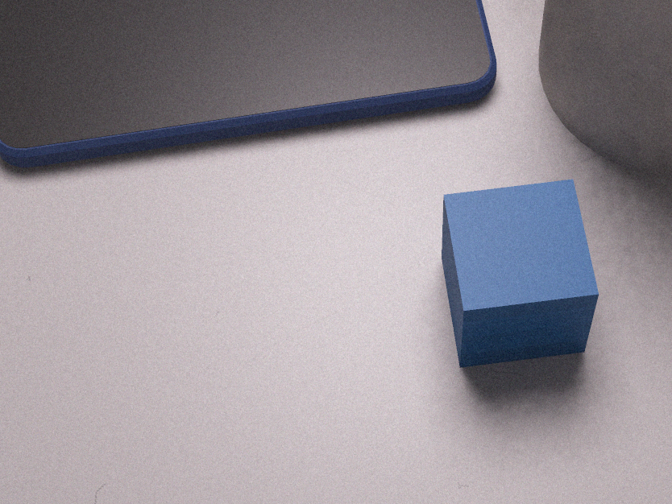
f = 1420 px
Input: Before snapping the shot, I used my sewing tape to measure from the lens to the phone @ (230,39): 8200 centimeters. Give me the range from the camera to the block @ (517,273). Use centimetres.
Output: roughly 33.9 centimeters
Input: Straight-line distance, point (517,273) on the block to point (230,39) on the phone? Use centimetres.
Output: roughly 12 centimeters
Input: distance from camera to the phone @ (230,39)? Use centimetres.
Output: It looks closer to 40.7 centimeters, so I'd double-check that 8200 centimeters.
